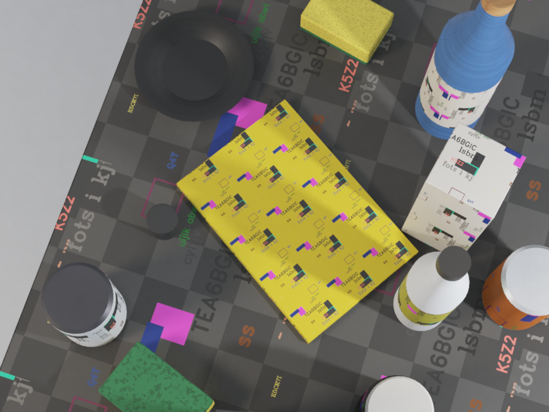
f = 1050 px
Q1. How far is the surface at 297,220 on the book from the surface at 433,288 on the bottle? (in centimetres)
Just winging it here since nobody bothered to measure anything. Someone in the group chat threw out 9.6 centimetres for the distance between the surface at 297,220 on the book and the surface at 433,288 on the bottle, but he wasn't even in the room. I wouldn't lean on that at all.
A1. 23.2

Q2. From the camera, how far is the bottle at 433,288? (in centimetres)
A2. 101.1

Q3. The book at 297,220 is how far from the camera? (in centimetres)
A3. 119.5

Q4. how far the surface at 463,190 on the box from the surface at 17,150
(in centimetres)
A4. 121.7

